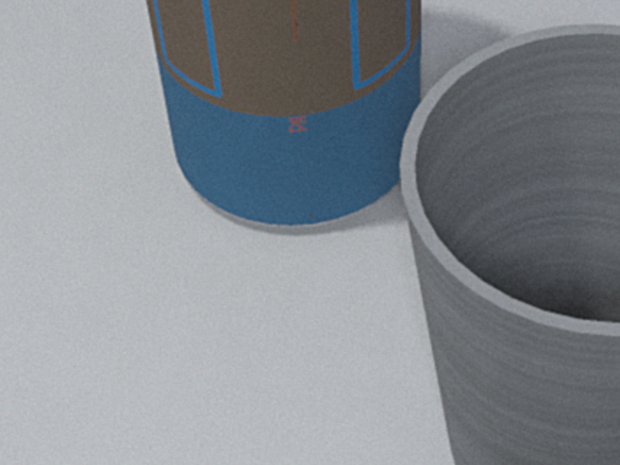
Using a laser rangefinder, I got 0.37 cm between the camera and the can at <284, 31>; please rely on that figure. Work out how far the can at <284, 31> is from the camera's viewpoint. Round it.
It looks closer to 0.37 m, so I'd double-check that 0.37 cm.

